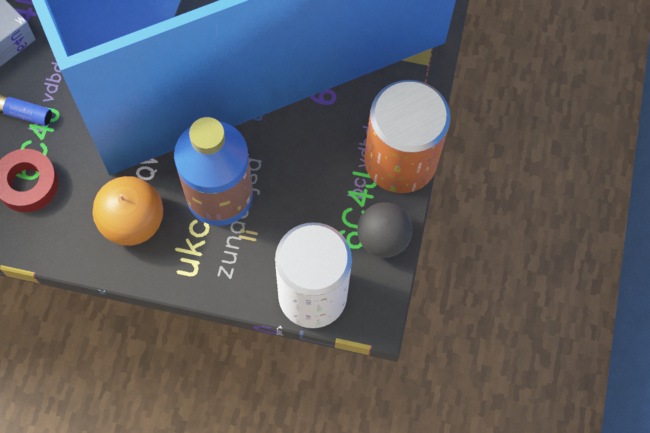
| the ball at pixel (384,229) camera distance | 96.2 cm. |
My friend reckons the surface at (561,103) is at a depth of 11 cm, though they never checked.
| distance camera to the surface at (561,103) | 179.2 cm. |
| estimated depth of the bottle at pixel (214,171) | 91.2 cm. |
